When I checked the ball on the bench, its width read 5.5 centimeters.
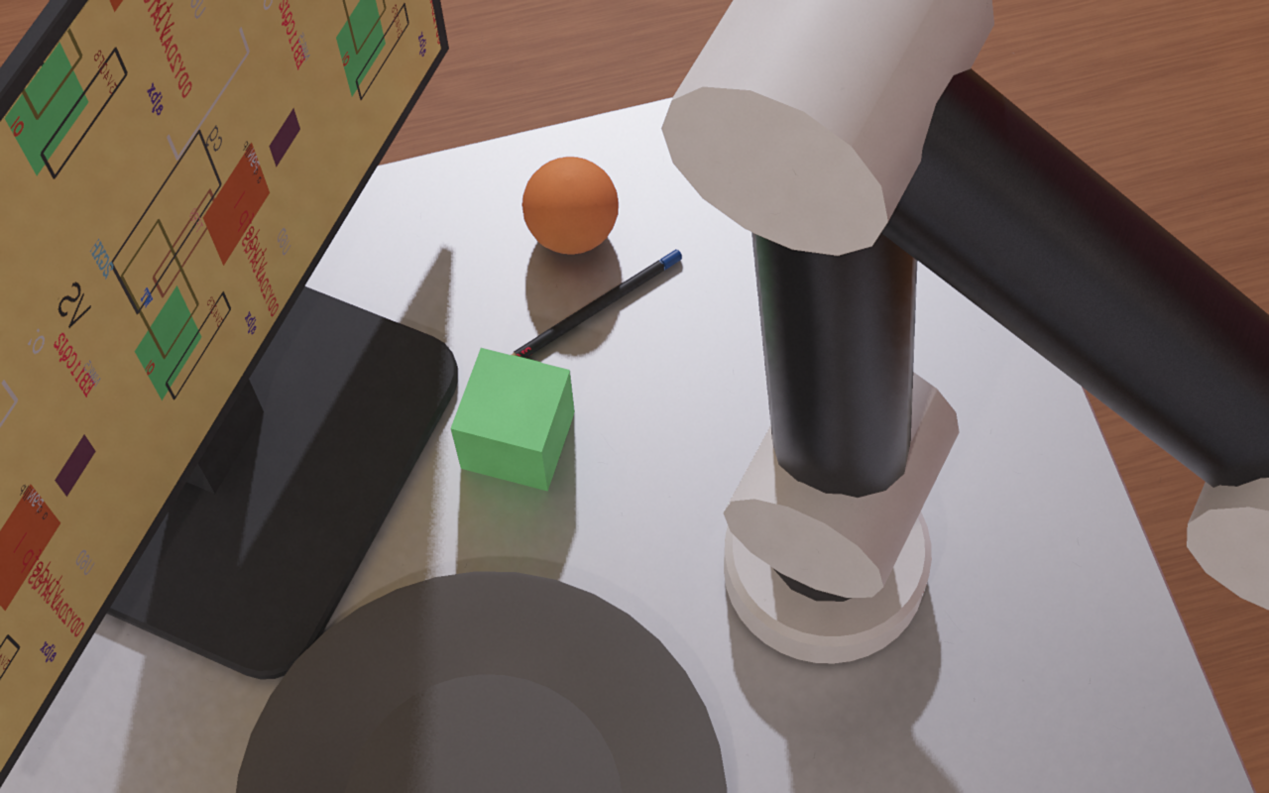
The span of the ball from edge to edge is 5.5 centimeters.
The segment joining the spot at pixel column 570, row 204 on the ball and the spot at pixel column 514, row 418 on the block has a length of 13.7 centimeters.
